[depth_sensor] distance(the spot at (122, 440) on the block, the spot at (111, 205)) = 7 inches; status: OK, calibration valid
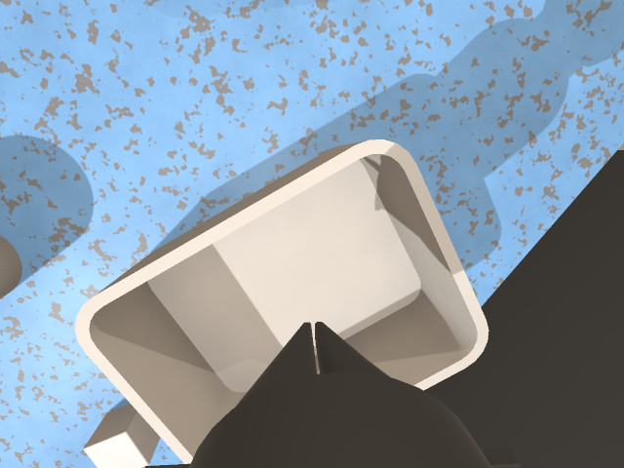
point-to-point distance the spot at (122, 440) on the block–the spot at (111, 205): 7 inches
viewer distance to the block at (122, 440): 9 inches
